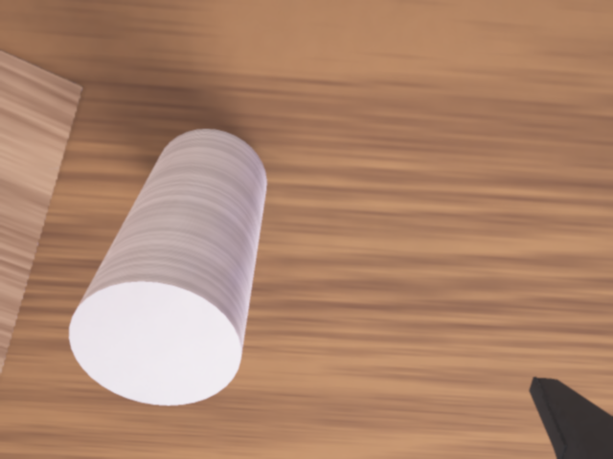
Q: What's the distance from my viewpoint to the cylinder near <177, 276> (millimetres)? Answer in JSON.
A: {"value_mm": 103}
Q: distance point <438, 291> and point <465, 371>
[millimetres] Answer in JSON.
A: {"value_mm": 43}
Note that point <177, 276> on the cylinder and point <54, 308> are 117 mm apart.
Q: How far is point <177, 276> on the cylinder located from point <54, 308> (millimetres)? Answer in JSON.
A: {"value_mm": 117}
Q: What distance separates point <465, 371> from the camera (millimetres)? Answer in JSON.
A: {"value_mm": 212}
